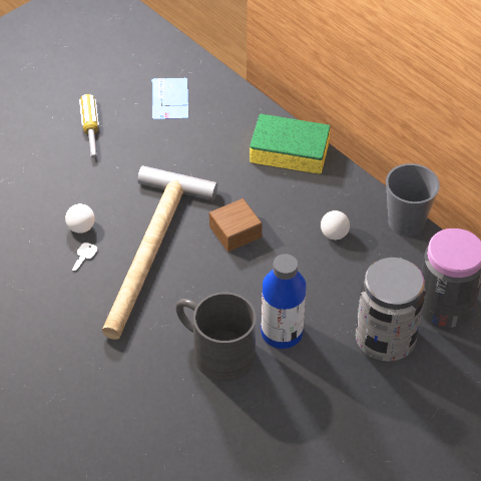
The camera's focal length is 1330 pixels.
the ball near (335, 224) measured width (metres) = 0.04
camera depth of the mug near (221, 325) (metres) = 1.71
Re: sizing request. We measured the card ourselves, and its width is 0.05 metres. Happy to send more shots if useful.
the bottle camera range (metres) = 1.55
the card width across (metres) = 0.05
